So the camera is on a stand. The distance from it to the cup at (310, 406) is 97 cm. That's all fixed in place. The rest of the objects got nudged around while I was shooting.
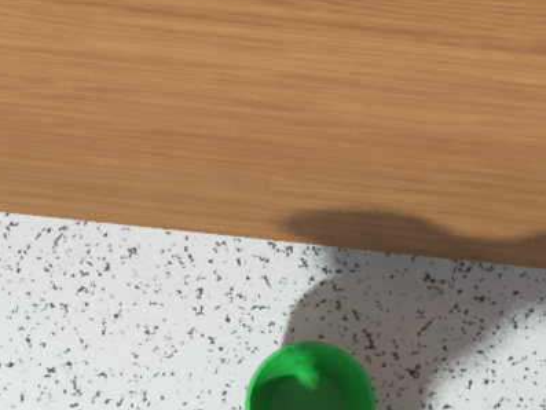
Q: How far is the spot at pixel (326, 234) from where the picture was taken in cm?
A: about 94.9 cm
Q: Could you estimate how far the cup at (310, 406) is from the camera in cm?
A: 97 cm
